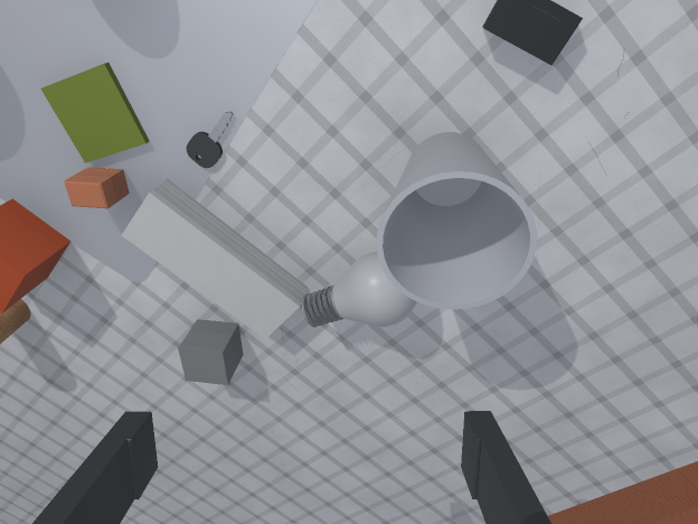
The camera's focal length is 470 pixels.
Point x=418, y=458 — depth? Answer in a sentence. The distance between the lens and point x=418, y=458 is 453 mm.
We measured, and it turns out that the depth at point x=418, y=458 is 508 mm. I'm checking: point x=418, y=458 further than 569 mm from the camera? No
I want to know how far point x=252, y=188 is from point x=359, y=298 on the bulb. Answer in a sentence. A string stretched from point x=359, y=298 on the bulb to point x=252, y=188 would measure 122 mm.
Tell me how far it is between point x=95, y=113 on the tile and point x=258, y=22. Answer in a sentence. The 3D distance between point x=95, y=113 on the tile and point x=258, y=22 comes to 145 mm.
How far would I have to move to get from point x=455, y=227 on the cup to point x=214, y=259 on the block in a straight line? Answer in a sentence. The Euclidean distance from point x=455, y=227 on the cup to point x=214, y=259 on the block measures 189 mm.
